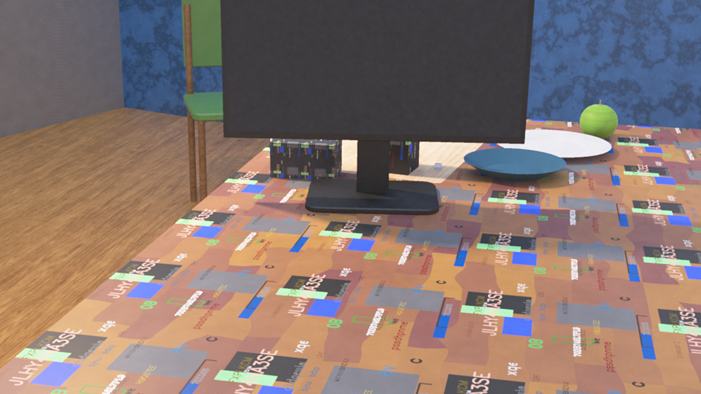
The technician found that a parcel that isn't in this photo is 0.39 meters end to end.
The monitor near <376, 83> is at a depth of 1.6 meters.
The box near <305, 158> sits 1.76 meters from the camera.
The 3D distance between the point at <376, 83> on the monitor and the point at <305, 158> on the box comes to 0.23 meters.
